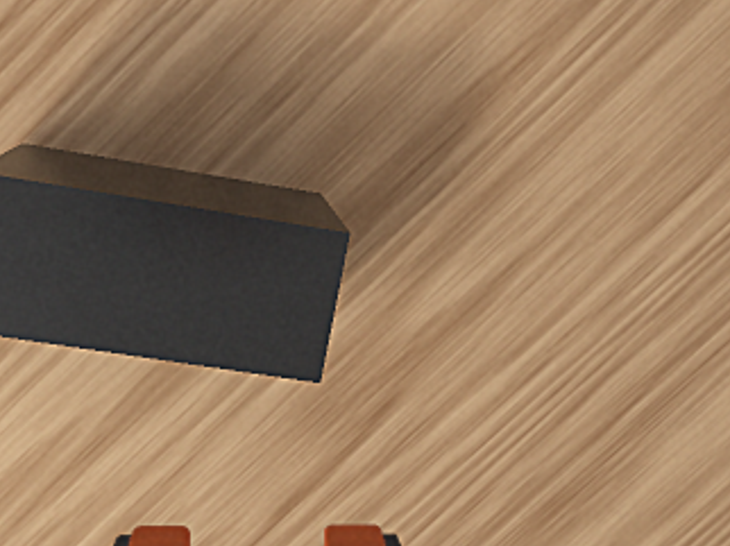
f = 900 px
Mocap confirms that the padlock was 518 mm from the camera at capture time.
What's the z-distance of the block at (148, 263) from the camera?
about 221 mm
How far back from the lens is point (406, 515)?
about 321 mm
